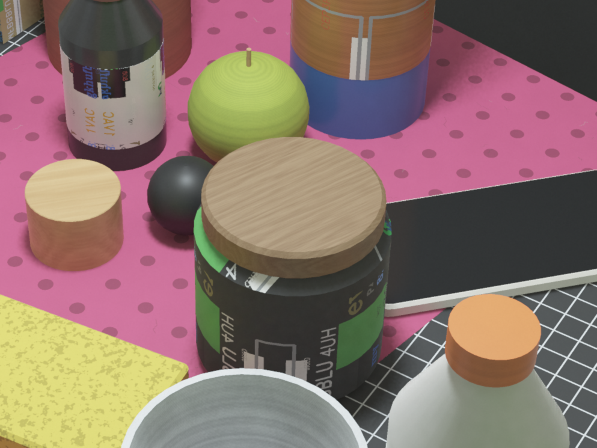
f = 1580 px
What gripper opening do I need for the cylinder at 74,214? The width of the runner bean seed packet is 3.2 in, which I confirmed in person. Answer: Probably around 1.8 in.
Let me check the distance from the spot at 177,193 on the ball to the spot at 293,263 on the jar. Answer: roughly 5.3 in
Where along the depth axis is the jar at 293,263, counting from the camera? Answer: 25.5 in from the camera.
